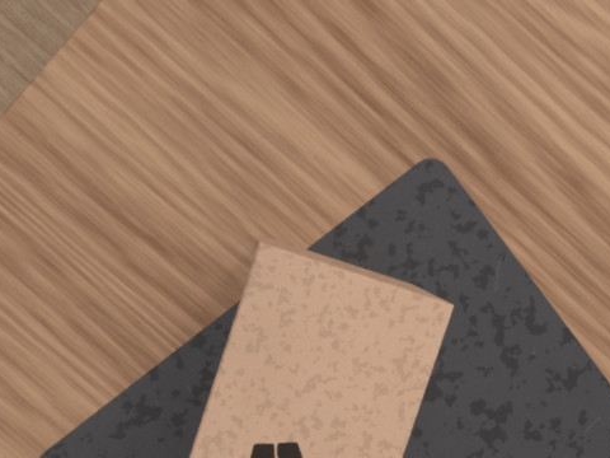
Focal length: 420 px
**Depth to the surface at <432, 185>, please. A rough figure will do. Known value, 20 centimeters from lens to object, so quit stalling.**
20 centimeters.

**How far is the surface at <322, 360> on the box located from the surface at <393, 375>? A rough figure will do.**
3 centimeters.

